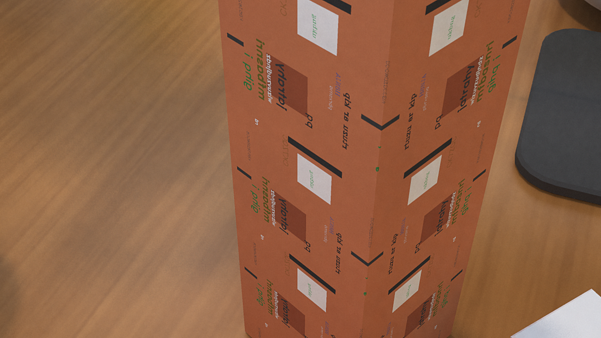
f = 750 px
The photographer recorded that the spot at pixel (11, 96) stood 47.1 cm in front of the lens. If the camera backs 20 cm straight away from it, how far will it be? That comes to 67.1 cm.
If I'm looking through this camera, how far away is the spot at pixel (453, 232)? The camera sees the spot at pixel (453, 232) at a depth of 27.6 cm.
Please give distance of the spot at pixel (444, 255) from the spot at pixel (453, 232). Measured point to point, the spot at pixel (444, 255) and the spot at pixel (453, 232) are 1.1 cm apart.
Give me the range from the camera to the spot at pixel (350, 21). The camera sees the spot at pixel (350, 21) at a depth of 18.6 cm.
